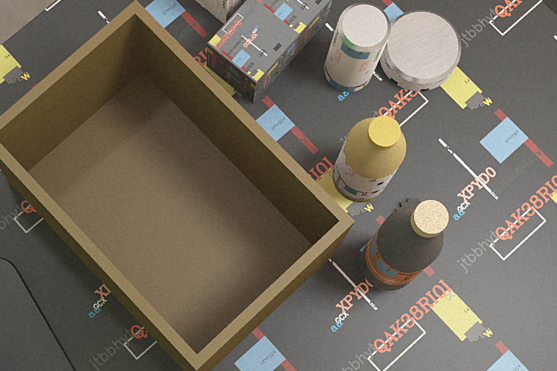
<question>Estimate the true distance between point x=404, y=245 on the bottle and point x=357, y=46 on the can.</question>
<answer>Straight line: 21.3 cm.</answer>
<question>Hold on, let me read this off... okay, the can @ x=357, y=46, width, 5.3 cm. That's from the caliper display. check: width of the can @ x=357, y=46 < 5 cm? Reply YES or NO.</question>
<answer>NO</answer>
